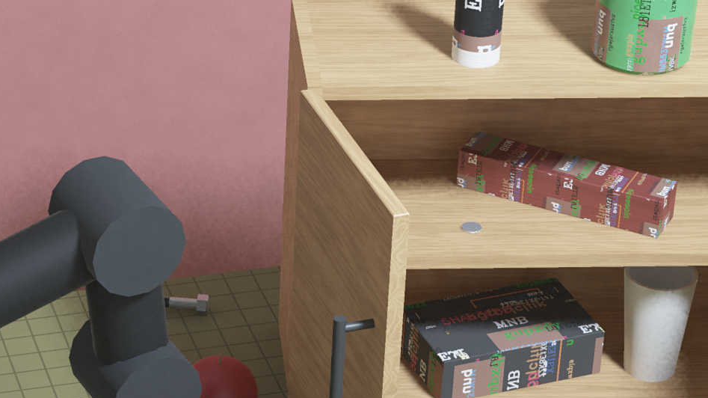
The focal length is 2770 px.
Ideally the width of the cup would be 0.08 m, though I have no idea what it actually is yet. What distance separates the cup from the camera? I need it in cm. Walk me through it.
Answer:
Physical size ≈ 5.7 cm
Edge pixels: (624, 323), (685, 323)
Size in the image = 685 - 624 = 61 px
Distance from the camera = focal length × physical size / size in the image = 2770 × 5.7 / 61 = 258.8 cm
